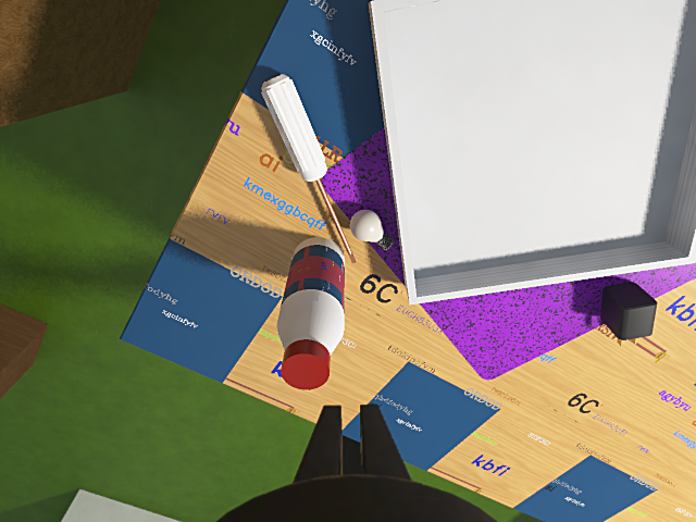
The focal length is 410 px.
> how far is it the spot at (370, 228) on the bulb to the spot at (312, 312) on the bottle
3.7 inches
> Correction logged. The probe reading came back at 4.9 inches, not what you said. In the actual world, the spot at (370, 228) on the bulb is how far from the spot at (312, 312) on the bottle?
4.9 inches
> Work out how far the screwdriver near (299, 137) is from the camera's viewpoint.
15.8 inches
